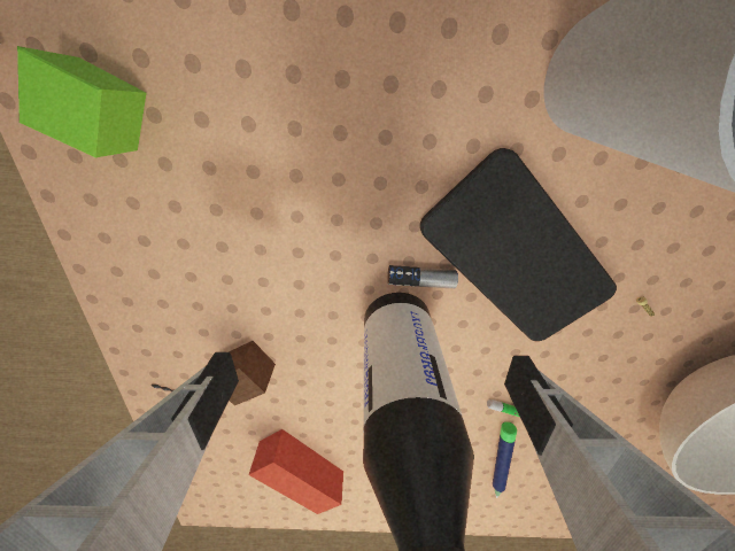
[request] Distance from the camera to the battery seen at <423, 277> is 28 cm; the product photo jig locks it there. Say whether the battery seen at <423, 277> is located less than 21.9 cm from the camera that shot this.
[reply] no
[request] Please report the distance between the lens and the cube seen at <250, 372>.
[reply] ~31.4 cm
